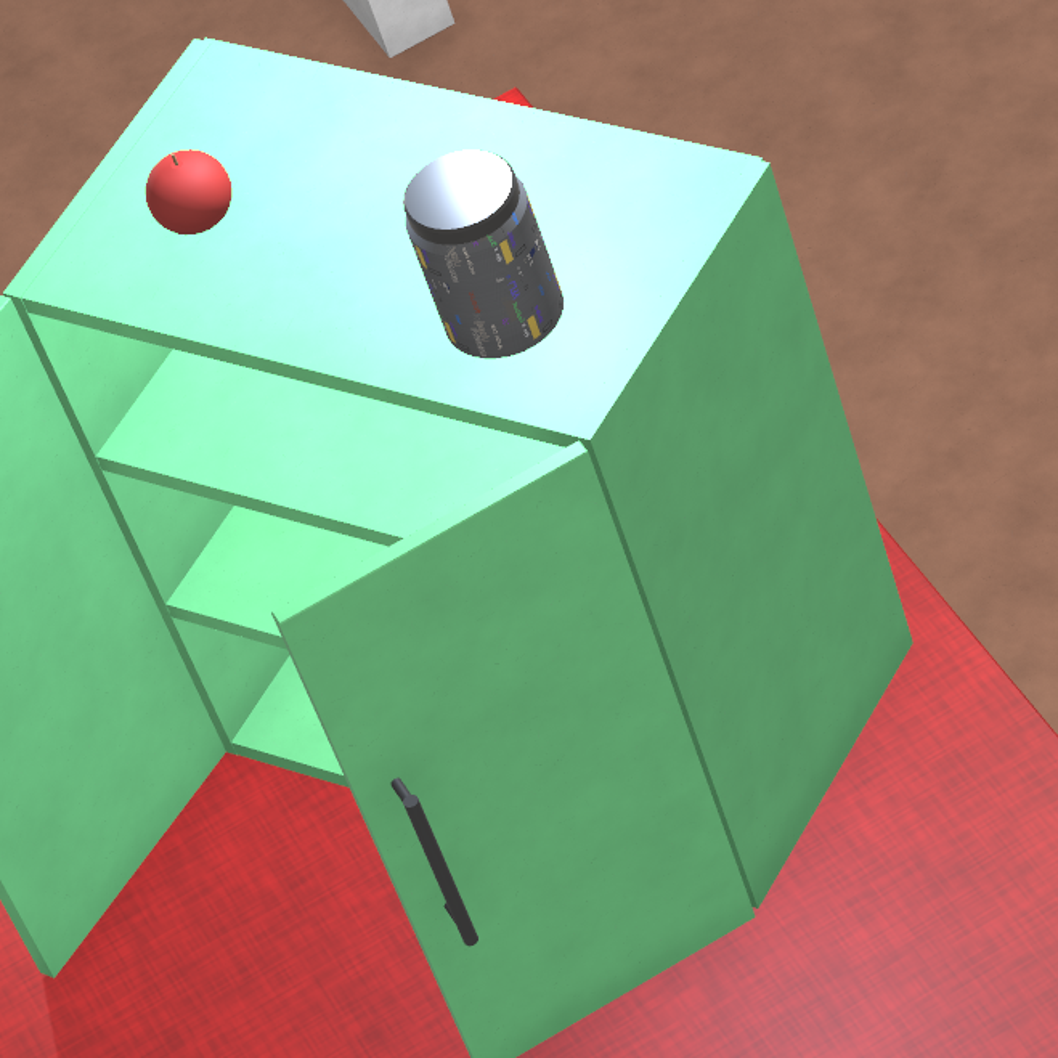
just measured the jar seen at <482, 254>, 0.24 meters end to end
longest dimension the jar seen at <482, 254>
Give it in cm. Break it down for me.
Real size = 24.0 cm (your figure)
There's nothing to calculate: the length is 24.0 cm.
